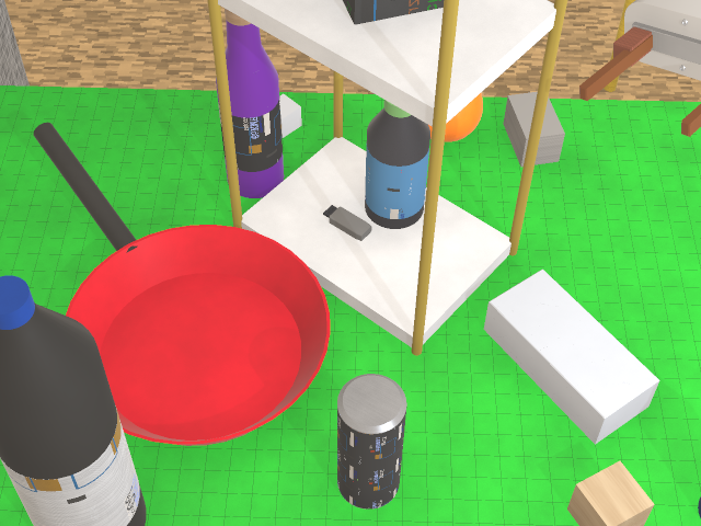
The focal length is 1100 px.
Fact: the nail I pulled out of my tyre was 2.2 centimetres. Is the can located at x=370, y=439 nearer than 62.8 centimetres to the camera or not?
no
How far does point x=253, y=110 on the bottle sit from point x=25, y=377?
Approximately 42.7 centimetres.
